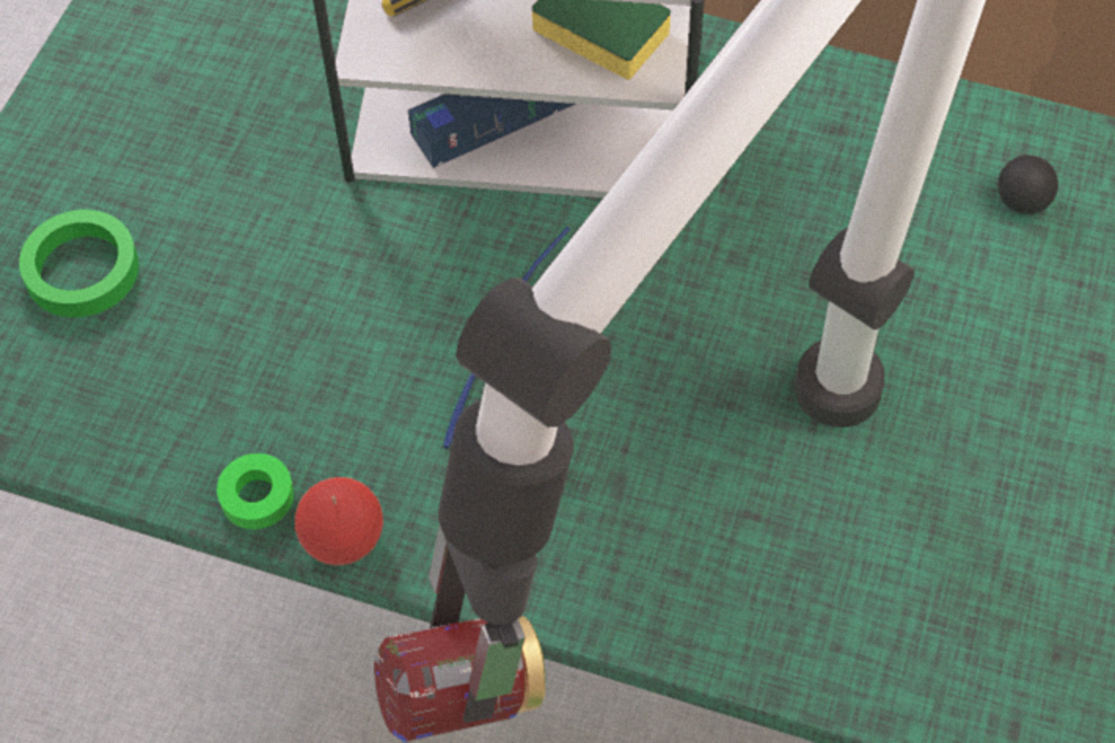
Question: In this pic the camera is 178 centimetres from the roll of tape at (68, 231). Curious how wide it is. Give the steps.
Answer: Depth: about 178.0 cm, as given
Opposite edges: (23, 282), (134, 245)
Size in the image = sqrt((134 - 23)^2 + (282 - 245)^2) = 117 px
Focal length: about 1950 px
Real size = depth * size in the image / focal length = 178.0 * 117 / 1950 = 10.7 cm
